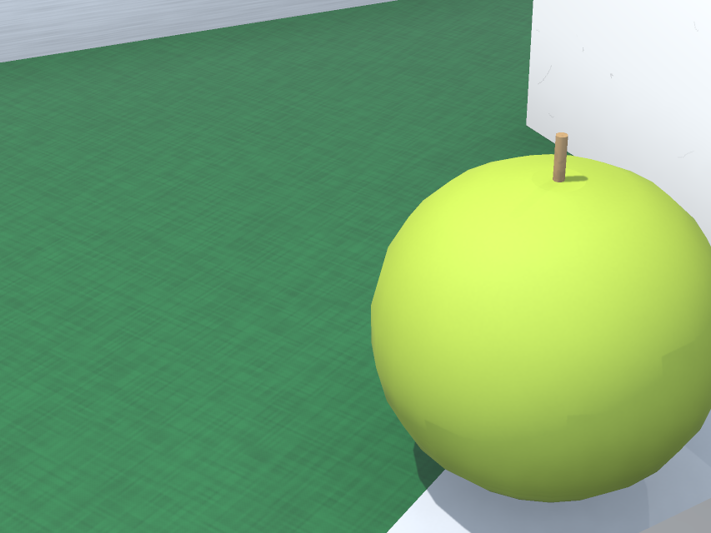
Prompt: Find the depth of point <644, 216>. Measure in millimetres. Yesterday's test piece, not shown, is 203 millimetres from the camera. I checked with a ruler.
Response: around 277 millimetres

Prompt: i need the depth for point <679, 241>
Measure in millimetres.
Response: around 277 millimetres

